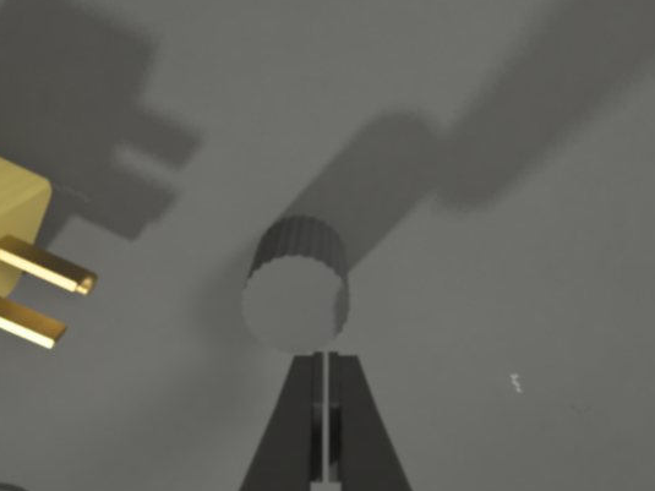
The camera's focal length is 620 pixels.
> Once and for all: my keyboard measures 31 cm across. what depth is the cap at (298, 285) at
The depth is 10.8 cm.
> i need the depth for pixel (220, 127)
It's 12.2 cm away.
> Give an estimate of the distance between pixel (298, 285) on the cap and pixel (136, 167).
Around 4.4 cm.
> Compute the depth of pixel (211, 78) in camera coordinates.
About 11.9 cm.
